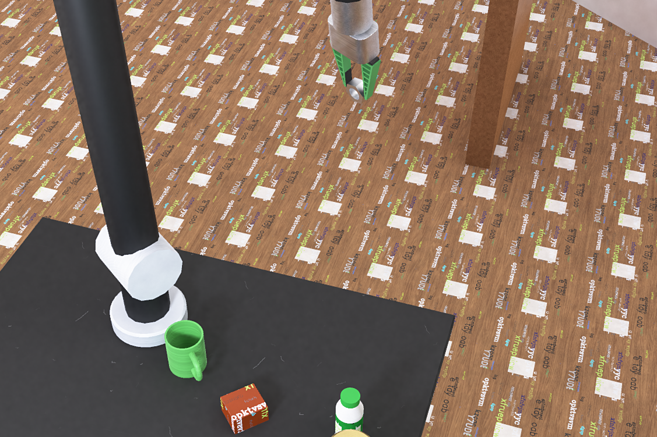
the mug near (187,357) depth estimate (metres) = 1.54
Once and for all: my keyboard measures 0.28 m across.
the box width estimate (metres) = 0.07
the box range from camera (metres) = 1.48
